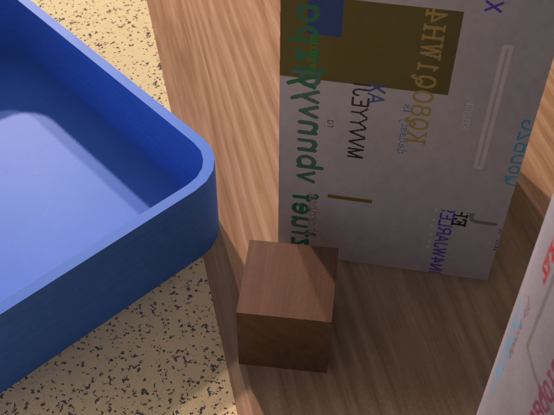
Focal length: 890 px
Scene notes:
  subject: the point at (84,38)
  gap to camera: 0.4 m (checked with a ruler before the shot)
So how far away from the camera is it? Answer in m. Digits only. 0.4
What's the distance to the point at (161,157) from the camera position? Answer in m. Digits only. 0.332
